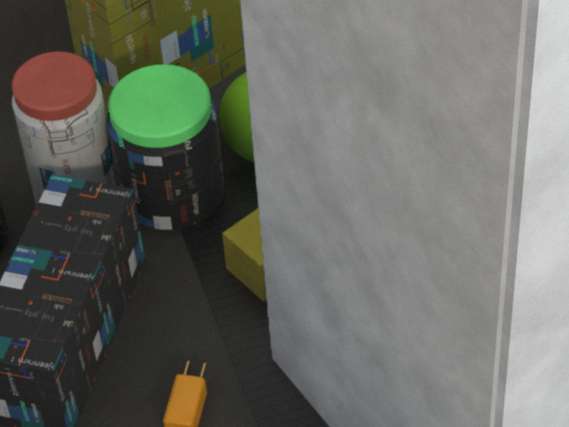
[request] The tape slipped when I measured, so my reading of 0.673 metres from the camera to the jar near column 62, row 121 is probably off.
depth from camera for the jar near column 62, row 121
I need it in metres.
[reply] I'd estimate 1.327 metres.
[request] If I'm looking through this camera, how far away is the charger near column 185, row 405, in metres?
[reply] 1.273 metres or so.
